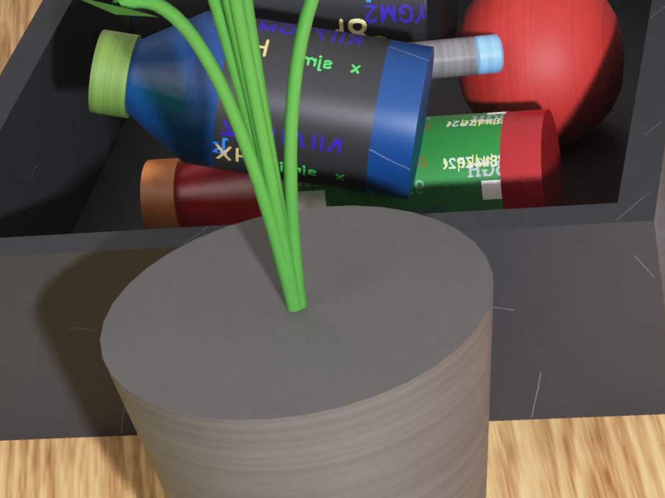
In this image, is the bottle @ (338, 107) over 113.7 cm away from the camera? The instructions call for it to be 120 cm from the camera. No.
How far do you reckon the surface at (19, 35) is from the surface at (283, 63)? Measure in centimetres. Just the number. 33.5
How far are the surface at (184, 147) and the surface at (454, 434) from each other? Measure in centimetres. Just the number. 21.6
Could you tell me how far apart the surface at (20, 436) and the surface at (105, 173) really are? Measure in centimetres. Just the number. 18.6
